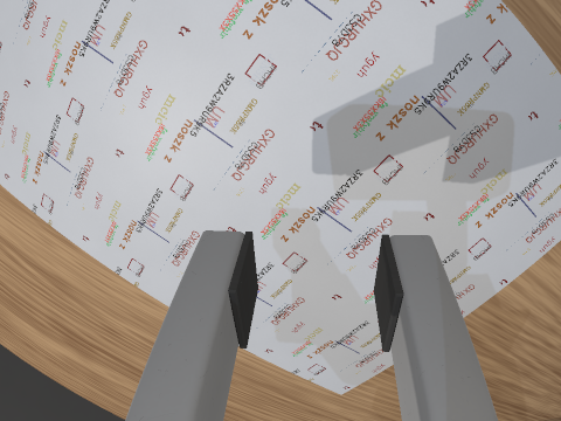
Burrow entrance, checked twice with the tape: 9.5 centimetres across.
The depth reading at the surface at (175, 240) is 16.7 centimetres.
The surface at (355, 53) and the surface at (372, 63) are 0.7 centimetres apart.
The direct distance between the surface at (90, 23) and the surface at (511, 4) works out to 15.7 centimetres.
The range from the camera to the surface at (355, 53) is 11.4 centimetres.
